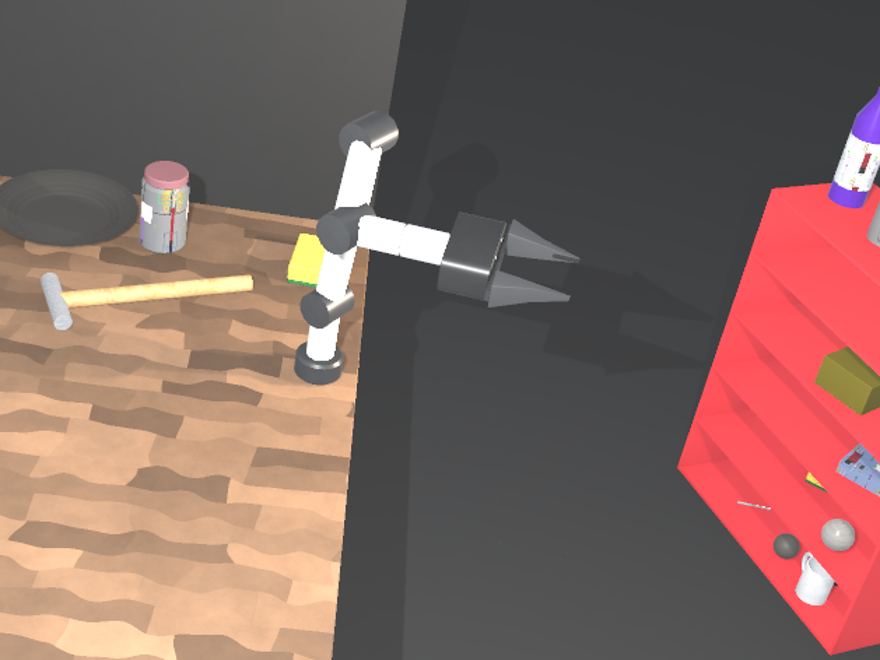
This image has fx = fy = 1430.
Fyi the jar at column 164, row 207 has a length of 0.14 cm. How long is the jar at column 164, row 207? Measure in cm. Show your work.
0.14 cm can't be right, so I'll go by the picture.
Depth ≈ 221.1 cm
Edges: (162, 253), (167, 161)
Span in pixels = √((167 - 162)² + (253 - 161)²) = 92 px
Actual span = depth × span in pixels / focal length = 221.1 × 92 / 1430 = 14.2 cm
